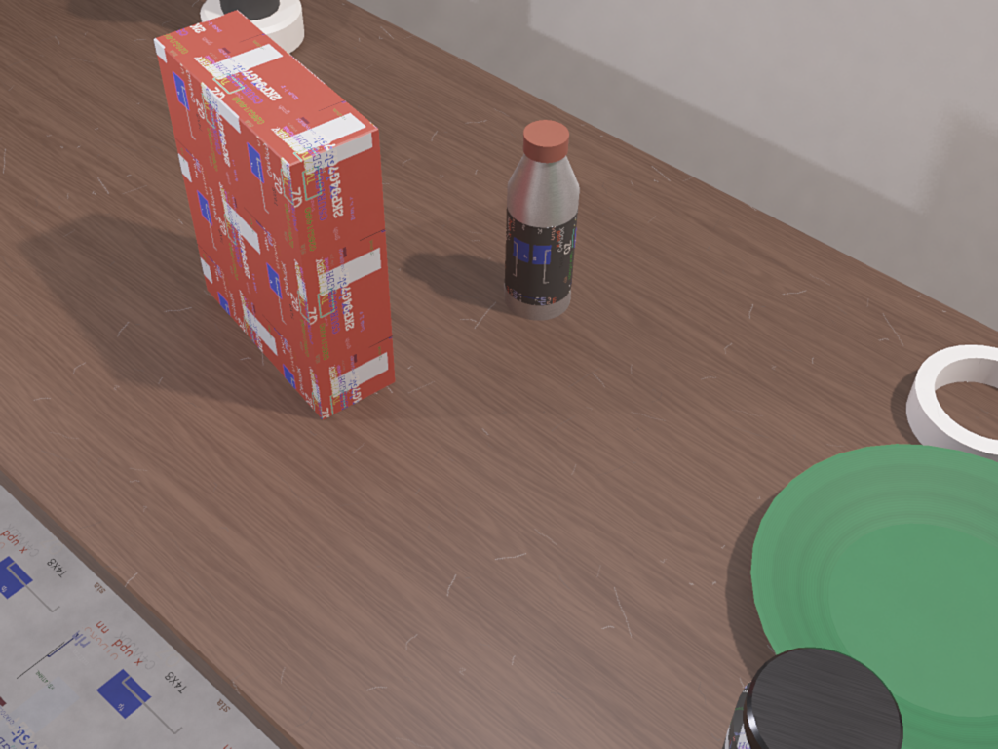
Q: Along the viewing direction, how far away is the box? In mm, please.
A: ~694 millimeters.
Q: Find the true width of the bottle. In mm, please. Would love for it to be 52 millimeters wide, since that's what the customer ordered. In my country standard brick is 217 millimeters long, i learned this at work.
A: ~49 millimeters.
